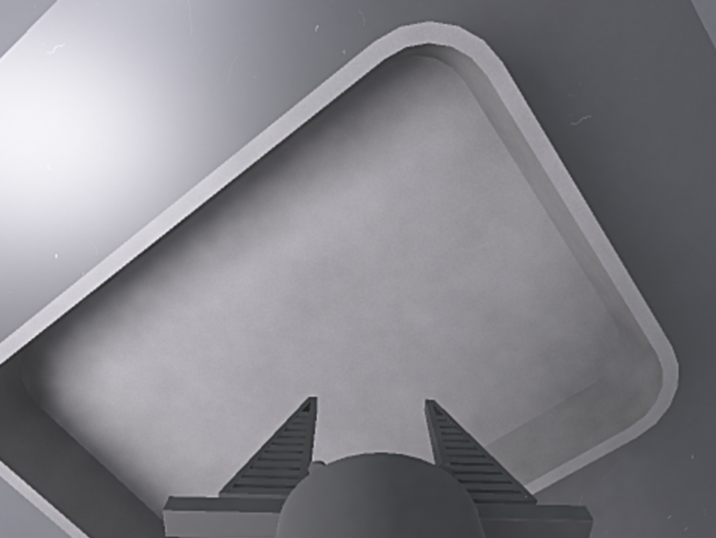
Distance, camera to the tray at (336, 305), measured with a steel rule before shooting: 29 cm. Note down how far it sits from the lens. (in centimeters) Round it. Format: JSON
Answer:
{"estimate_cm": 29}
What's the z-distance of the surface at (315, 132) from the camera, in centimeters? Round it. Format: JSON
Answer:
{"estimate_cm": 26}
